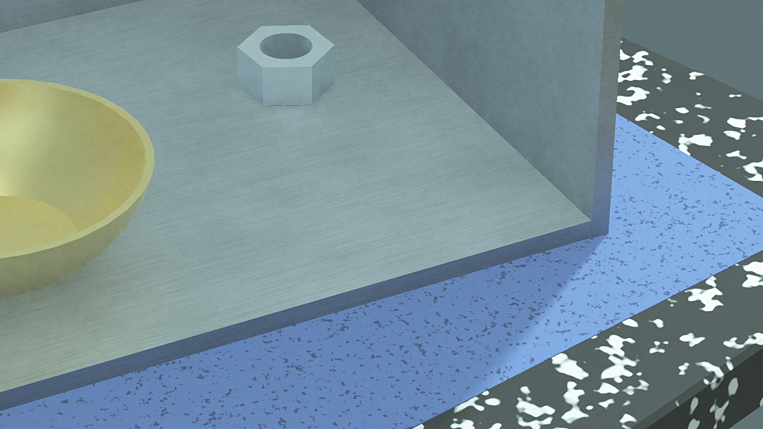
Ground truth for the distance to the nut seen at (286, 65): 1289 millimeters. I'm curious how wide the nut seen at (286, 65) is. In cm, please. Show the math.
Depth ≈ 128.9 cm (your figure)
Edge pixels: (237, 65), (334, 65)
Span in pixels = 334 - 237 = 97 px
Focal length ≈ 2590 px
True span = depth × span in pixels / focal length = 128.9 × 97 / 2590 = 4.8 cm
